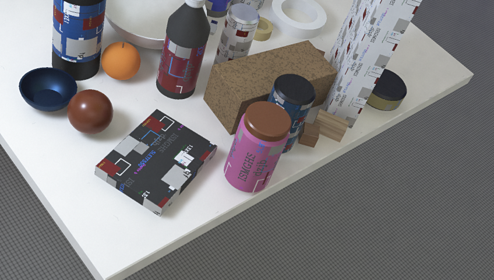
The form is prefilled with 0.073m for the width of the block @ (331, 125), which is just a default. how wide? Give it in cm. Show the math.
Distance from the camera ≈ 105.1 cm
Edge pixels: (315, 119), (344, 132)
Apparent size = √((344 − 315)² + (132 − 119)²) = 32 px
Focal length ≈ 630 px
Physical size = distance from the camera × apparent size / focal length = 105.1 × 32 / 630 = 5.3 cm
